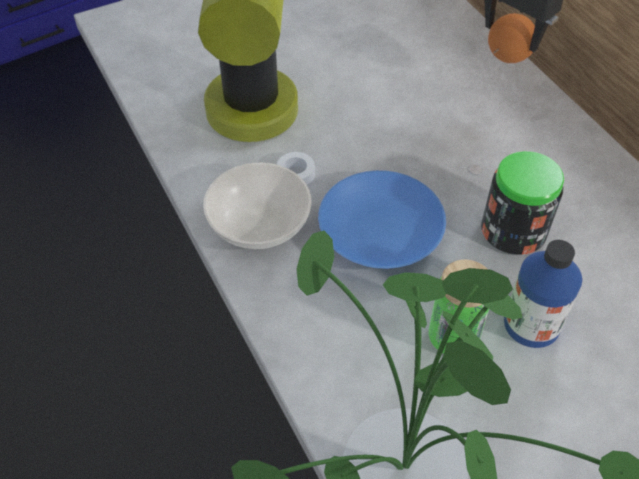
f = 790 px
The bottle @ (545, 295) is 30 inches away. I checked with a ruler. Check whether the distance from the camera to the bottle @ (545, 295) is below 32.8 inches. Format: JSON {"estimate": true}
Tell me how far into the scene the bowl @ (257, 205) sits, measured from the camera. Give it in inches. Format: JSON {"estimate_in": 37.4}
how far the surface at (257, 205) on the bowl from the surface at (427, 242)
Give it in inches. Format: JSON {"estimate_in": 8.2}
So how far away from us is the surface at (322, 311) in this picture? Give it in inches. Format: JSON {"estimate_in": 33.9}
